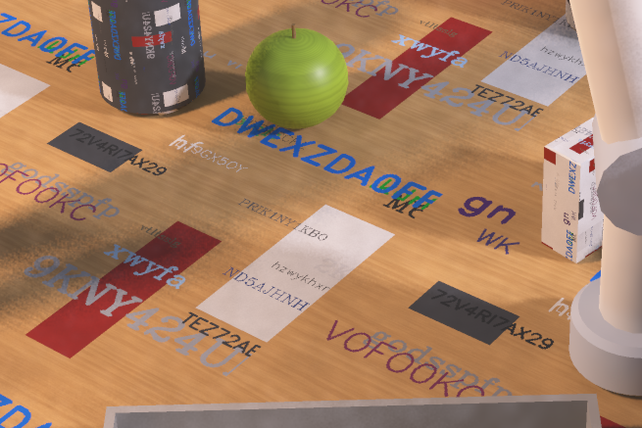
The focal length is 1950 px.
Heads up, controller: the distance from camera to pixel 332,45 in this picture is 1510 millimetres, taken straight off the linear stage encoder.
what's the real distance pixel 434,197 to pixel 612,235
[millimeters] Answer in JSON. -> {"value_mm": 250}
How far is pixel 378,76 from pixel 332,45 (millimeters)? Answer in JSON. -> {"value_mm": 89}
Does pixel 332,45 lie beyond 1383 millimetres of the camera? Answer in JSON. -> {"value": true}
